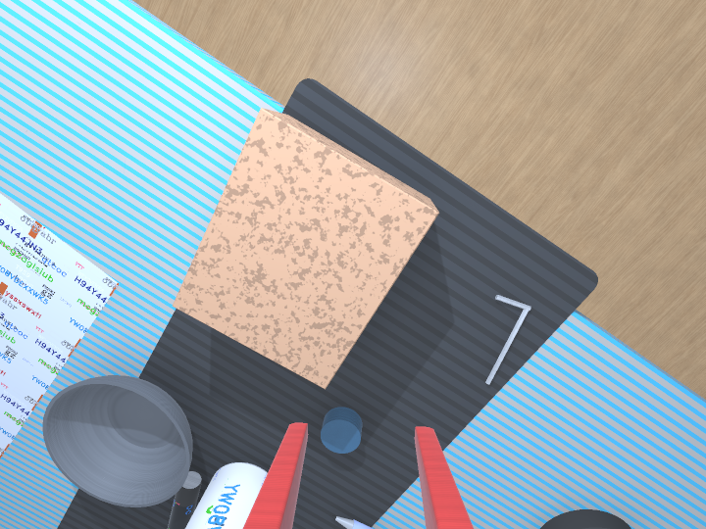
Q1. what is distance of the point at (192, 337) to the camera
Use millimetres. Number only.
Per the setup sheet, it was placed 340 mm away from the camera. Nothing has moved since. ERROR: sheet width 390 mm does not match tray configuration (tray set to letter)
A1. 340

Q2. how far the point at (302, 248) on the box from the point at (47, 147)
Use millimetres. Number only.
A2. 226

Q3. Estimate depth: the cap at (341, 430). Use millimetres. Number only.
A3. 332

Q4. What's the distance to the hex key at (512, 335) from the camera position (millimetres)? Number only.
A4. 308

